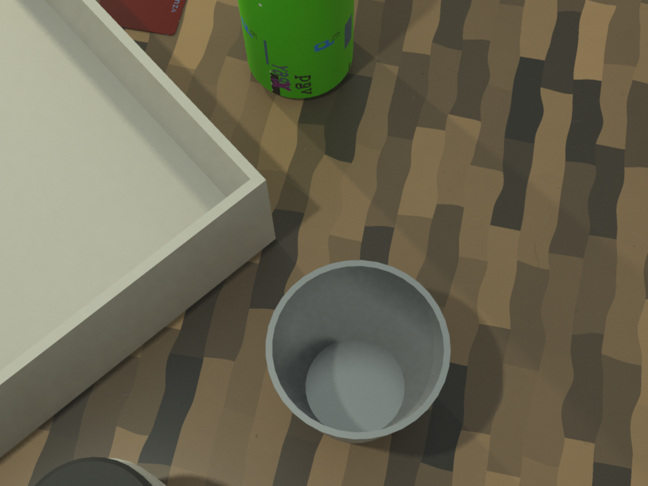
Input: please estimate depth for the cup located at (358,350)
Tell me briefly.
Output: 48.8 centimeters.
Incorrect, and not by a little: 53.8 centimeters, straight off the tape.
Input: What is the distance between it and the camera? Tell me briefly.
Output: 53.8 centimeters from the camera.
